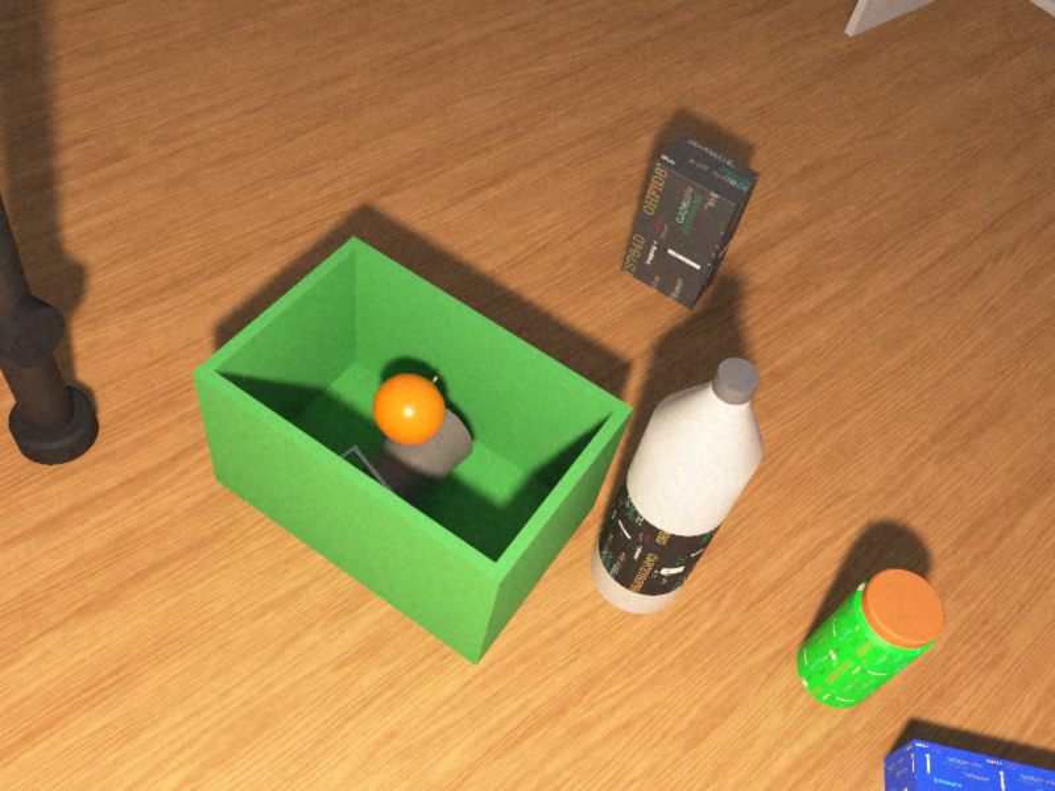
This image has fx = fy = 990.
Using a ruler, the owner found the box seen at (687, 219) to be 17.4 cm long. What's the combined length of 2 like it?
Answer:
34.8 cm
